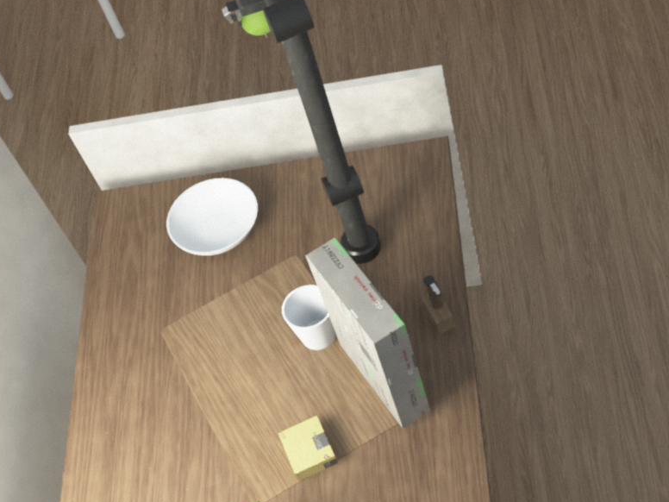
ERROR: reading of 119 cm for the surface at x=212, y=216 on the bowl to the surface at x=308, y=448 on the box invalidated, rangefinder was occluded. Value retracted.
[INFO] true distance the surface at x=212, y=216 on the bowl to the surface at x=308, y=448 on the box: 57 cm.
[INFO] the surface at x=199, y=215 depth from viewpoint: 231 cm.
